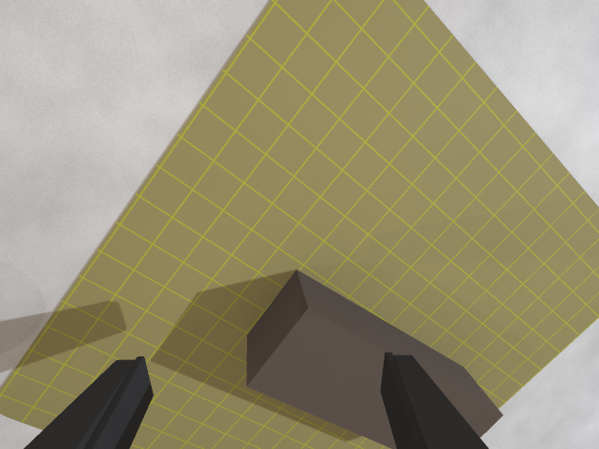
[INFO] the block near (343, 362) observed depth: 0.16 m.
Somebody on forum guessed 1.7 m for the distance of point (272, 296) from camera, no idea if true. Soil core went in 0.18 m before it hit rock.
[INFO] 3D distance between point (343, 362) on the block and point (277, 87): 0.13 m.
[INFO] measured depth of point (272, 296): 0.18 m.
